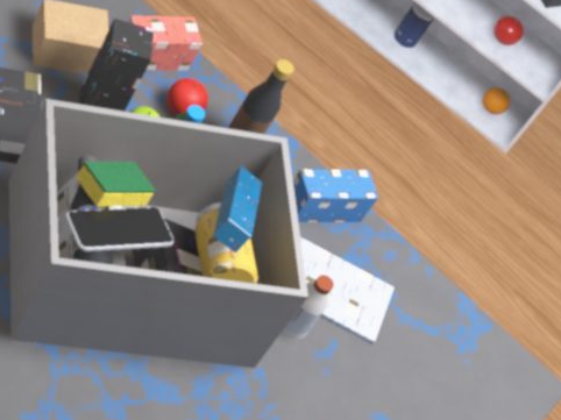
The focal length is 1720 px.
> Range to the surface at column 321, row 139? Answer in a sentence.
The z-distance from the camera to the surface at column 321, row 139 is 4.18 m.
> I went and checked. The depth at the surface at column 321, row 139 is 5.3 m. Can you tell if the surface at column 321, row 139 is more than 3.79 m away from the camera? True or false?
True.
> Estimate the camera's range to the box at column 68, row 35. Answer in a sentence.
The box at column 68, row 35 sits 3.69 m from the camera.
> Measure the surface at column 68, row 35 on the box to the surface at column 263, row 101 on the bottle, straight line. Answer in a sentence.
A string stretched from the surface at column 68, row 35 on the box to the surface at column 263, row 101 on the bottle would measure 0.45 m.
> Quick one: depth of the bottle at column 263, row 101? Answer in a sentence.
Along the camera's viewing axis, the bottle at column 263, row 101 is 3.65 m out.
